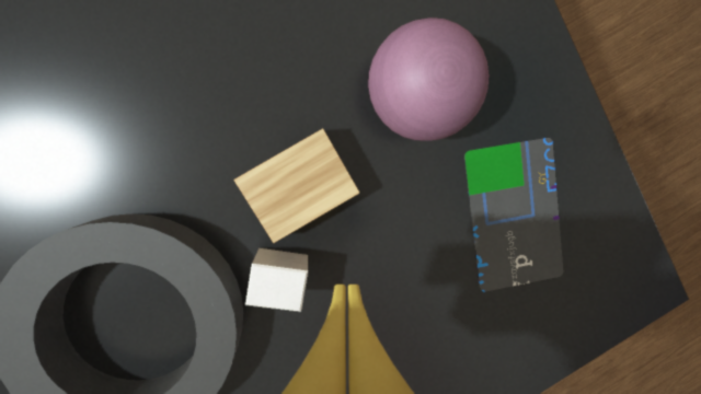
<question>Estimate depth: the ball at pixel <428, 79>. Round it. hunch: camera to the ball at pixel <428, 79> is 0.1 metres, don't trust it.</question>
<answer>0.17 metres</answer>
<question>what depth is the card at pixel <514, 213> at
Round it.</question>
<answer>0.24 metres</answer>
